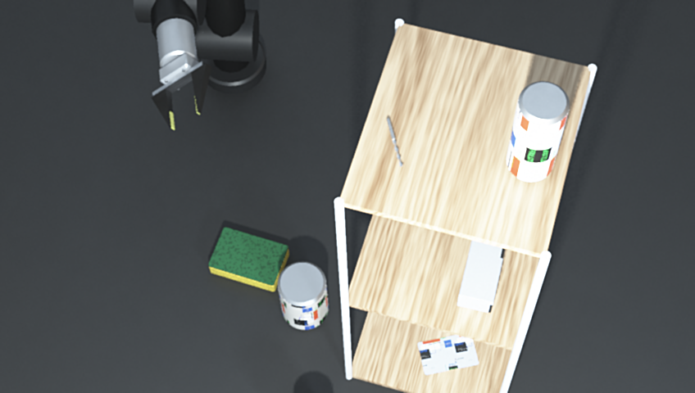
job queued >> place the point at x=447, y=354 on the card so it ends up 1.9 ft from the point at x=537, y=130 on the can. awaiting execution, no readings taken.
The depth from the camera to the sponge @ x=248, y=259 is 6.4 ft.
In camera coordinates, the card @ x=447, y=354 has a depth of 6.2 ft.
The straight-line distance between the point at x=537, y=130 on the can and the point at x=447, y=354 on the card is 2.4 ft.
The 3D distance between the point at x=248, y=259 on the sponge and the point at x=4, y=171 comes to 1.5 ft.
